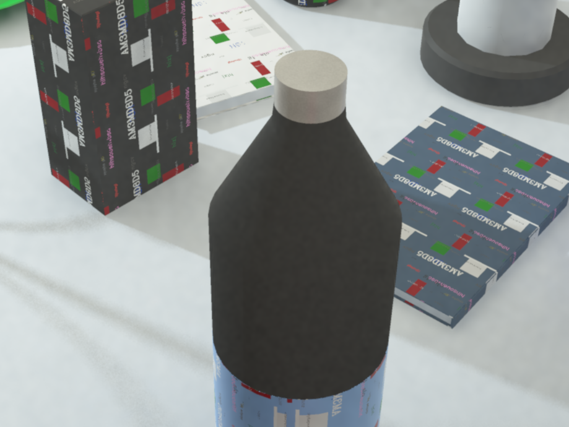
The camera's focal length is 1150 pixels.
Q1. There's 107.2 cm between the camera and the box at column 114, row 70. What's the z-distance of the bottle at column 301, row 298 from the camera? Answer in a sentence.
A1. Along the camera's viewing axis, the bottle at column 301, row 298 is 66.4 cm out.

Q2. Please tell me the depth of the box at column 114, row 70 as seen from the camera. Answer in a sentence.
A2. The range from the camera to the box at column 114, row 70 is 107.2 cm.

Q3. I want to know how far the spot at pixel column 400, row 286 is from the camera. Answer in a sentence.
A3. The camera sees the spot at pixel column 400, row 286 at a depth of 107.6 cm.

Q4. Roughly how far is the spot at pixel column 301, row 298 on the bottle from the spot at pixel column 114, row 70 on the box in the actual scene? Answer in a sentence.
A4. Measured in 3D, the distance from the spot at pixel column 301, row 298 on the bottle to the spot at pixel column 114, row 70 on the box is 47.7 cm.

